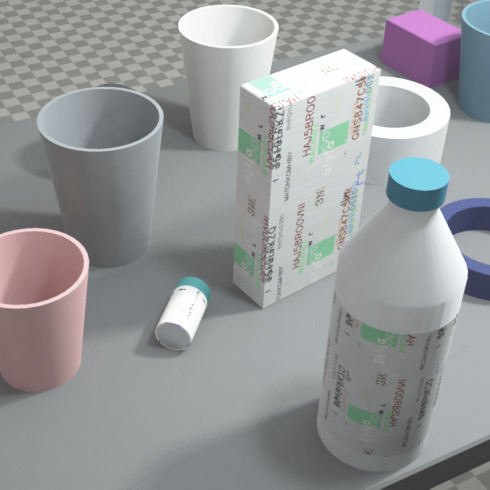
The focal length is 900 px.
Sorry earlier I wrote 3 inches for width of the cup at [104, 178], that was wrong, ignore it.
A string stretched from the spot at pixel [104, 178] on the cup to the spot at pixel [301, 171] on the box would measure 5.4 inches.
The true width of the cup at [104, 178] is 3.1 inches.
